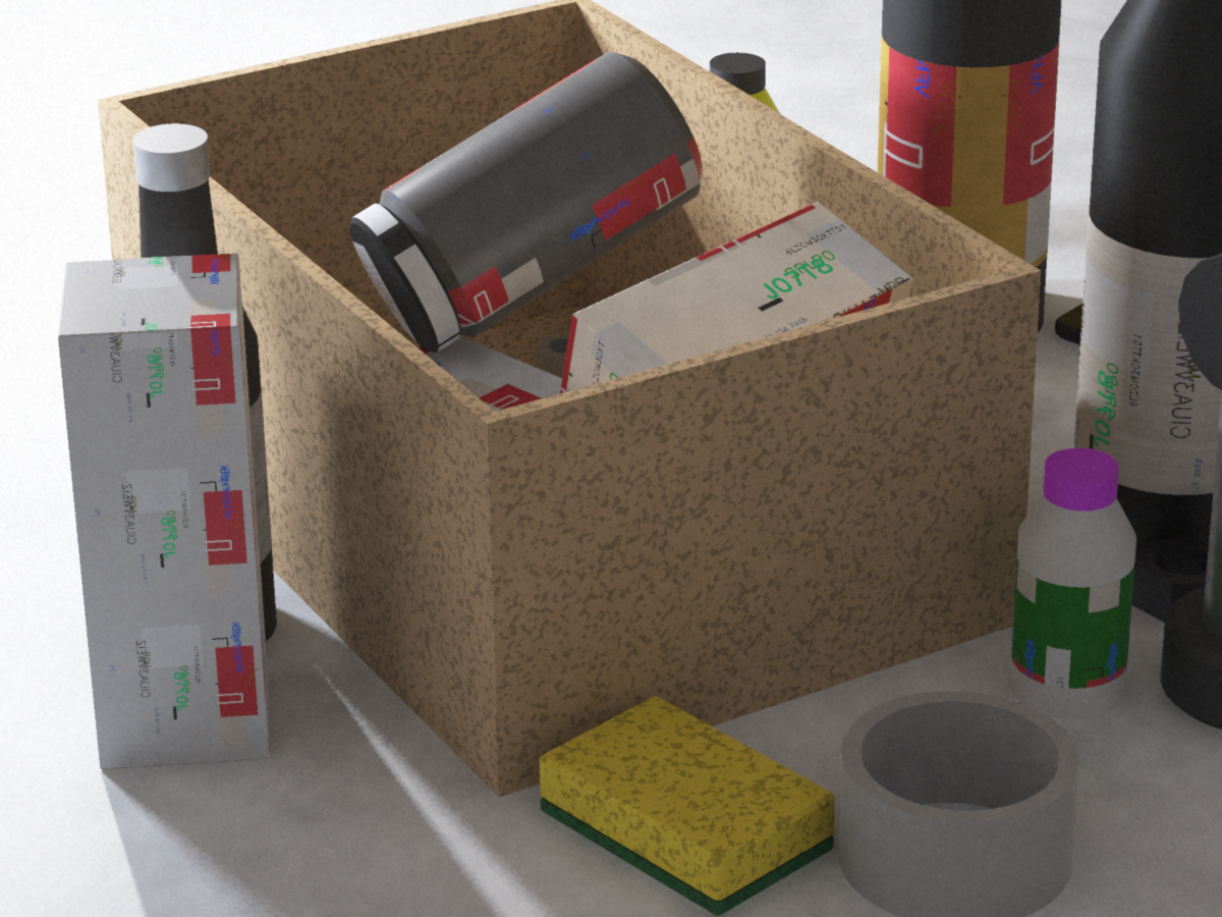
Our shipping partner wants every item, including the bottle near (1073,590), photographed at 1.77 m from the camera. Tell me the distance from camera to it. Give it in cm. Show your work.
Actual span ≈ 11.4 cm
Endpoints: (1065, 717), (1083, 449)
Span in the image = √((1083 − 1065)² + (717 − 449)²) = 269 px
Focal length ≈ 3360 px
Depth = focal length × actual span ÷ span in the image = 3360 × 11.4 ÷ 269 = 142.4 cm
